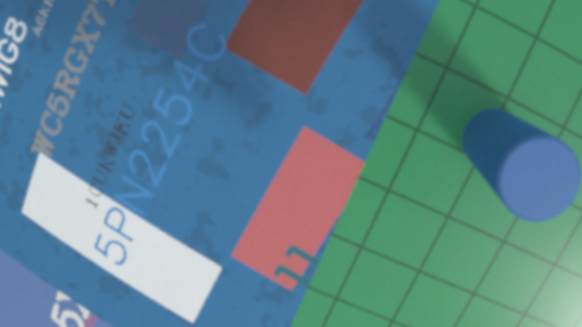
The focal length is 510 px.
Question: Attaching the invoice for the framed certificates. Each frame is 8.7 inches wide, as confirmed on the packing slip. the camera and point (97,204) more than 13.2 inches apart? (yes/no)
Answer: No

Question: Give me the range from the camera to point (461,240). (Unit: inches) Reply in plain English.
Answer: It's 7.8 inches away.

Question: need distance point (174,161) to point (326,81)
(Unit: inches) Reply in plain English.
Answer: About 2.8 inches apart.

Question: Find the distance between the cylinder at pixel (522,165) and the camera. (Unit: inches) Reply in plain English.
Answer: Roughly 5 inches from the viewpoint.

